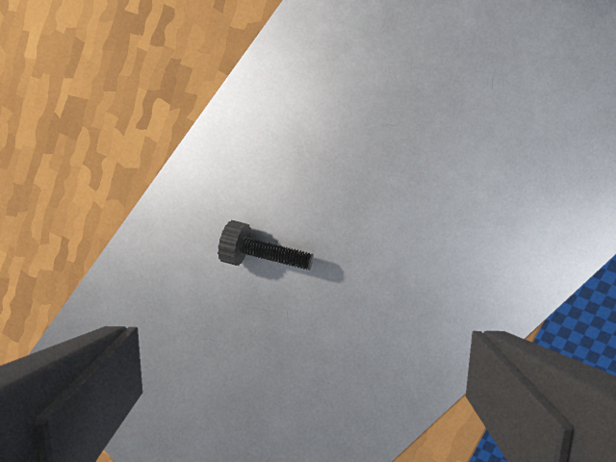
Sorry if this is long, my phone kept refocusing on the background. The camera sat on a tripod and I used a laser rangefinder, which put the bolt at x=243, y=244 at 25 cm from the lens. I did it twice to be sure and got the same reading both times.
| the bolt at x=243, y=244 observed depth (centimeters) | 25 |
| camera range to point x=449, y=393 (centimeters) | 25 |
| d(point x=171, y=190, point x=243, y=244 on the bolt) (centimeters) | 7 |
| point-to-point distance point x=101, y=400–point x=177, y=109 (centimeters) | 23 |
